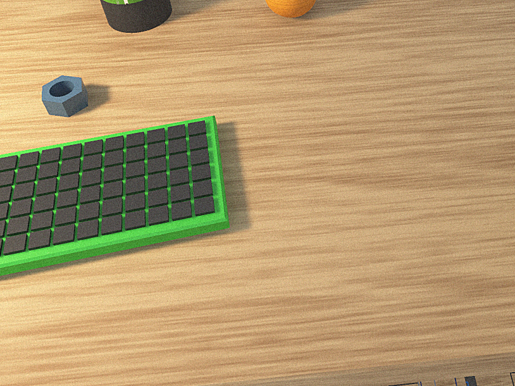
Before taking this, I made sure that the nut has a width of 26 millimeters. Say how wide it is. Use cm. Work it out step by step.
Physical span = 2.6 cm, as given
So the width is 2.6 cm.
